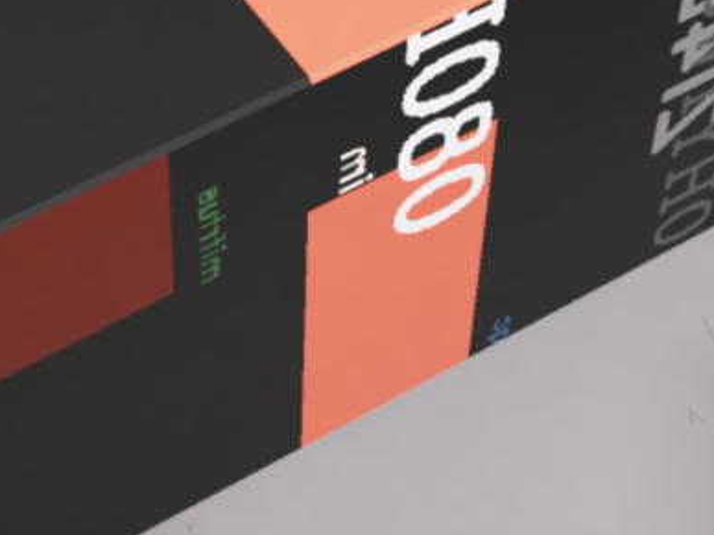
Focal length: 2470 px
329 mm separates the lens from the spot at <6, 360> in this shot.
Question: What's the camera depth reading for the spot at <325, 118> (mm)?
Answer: ~332 mm

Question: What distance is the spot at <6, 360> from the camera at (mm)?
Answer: 329 mm

